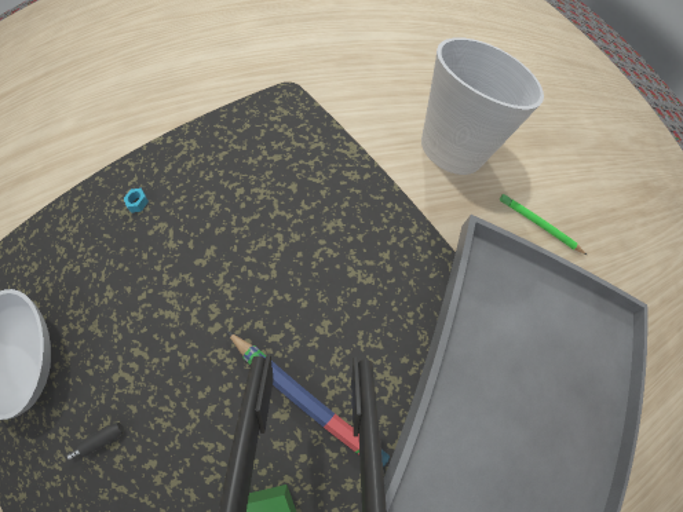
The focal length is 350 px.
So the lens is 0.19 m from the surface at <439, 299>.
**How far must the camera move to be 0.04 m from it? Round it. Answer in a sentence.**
Going by the figure you gave, it's 0.15 m.

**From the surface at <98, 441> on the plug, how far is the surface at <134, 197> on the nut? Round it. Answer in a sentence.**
The segment joining the surface at <98, 441> on the plug and the surface at <134, 197> on the nut has a length of 0.15 m.

